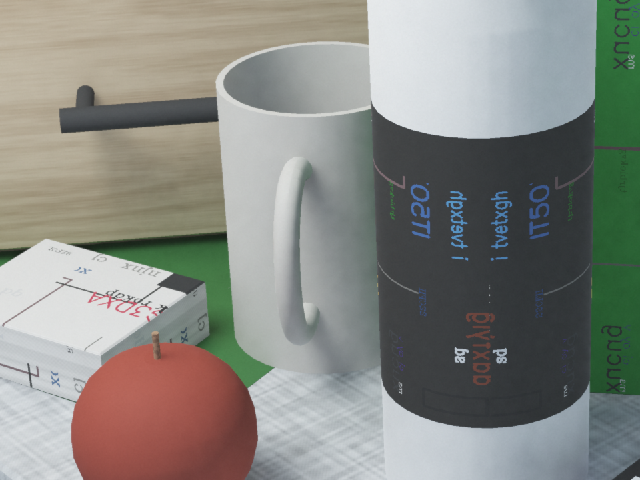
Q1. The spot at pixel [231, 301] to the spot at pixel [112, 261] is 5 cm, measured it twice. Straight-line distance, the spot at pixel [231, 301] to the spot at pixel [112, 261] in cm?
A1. 5 cm

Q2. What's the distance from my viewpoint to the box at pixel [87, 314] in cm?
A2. 69.6 cm

